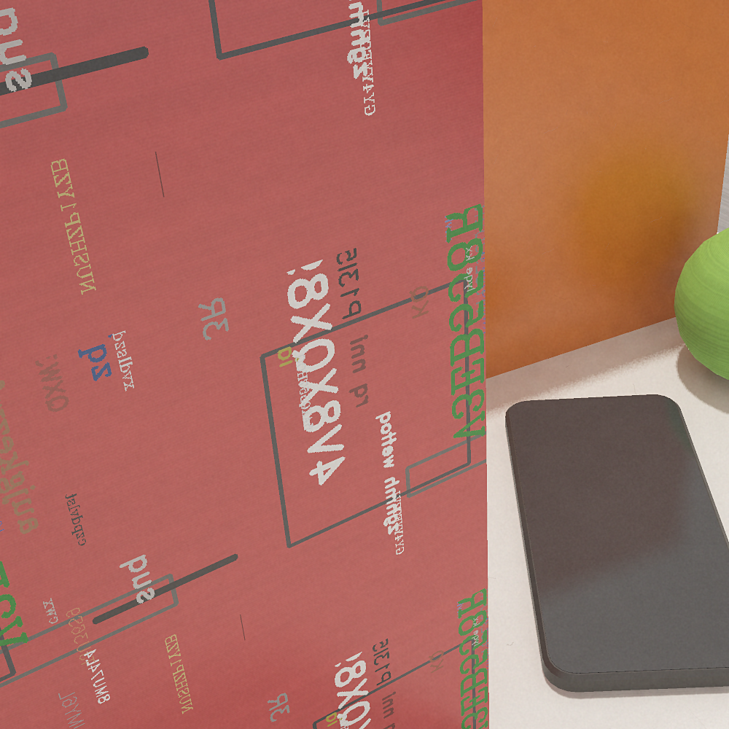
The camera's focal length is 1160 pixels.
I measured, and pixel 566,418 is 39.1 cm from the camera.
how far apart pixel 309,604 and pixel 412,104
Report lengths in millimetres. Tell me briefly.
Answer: Measured in 3D, the distance from pixel 309,604 to pixel 412,104 is 104 mm.
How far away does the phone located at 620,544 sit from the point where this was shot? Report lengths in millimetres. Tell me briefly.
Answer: The phone located at 620,544 sits 340 mm from the camera.
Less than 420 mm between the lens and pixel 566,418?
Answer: Yes
